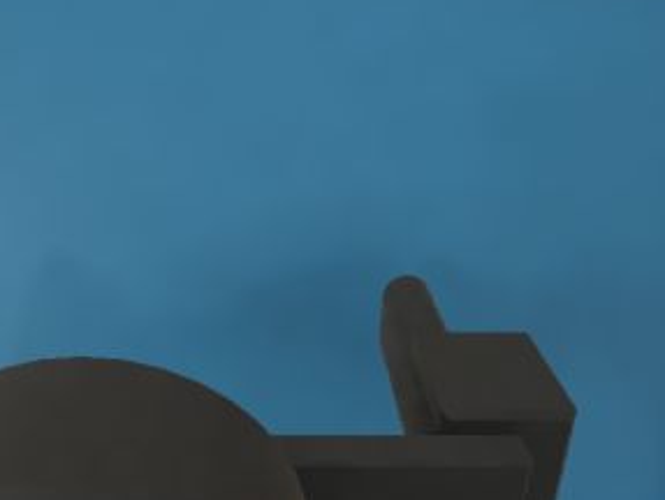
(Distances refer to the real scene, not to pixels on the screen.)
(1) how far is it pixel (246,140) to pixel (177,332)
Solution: 0.056 m
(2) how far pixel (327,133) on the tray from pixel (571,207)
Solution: 0.067 m
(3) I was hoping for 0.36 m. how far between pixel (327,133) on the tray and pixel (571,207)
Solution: 0.067 m
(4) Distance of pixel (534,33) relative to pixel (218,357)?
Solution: 0.122 m
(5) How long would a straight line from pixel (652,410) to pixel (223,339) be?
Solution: 0.111 m
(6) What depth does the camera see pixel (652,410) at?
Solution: 0.174 m
